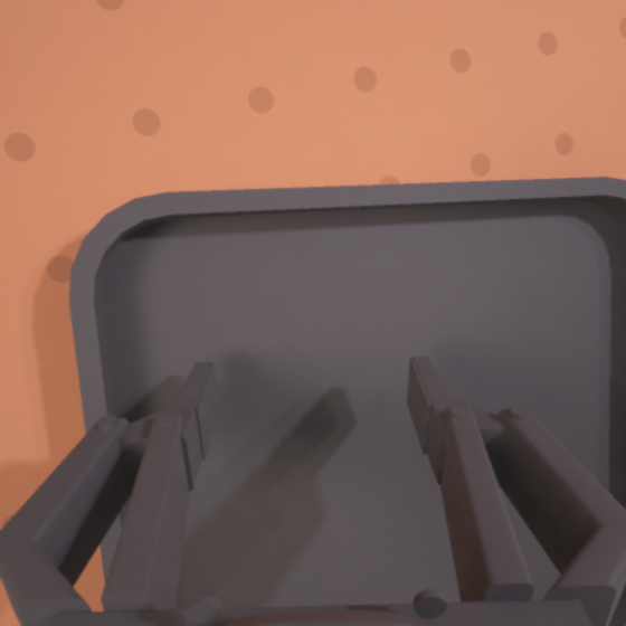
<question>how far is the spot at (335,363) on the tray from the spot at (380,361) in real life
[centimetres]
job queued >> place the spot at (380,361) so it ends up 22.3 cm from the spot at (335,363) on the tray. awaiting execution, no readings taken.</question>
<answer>1.7 cm</answer>
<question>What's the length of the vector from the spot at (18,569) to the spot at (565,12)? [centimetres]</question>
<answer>24.4 cm</answer>
